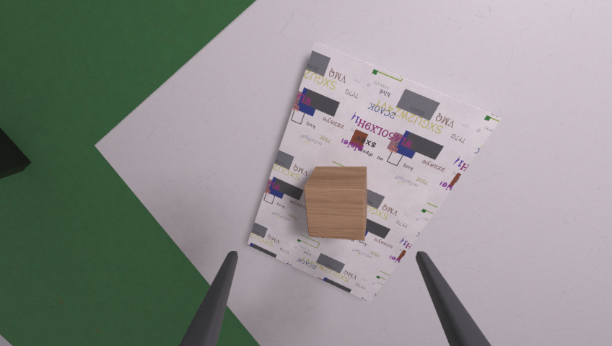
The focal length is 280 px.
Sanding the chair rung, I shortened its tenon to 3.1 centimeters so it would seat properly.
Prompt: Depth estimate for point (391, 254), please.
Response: around 27.8 centimeters

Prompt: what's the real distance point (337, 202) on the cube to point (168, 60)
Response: around 136.2 centimeters

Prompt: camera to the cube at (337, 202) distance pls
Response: around 21.6 centimeters

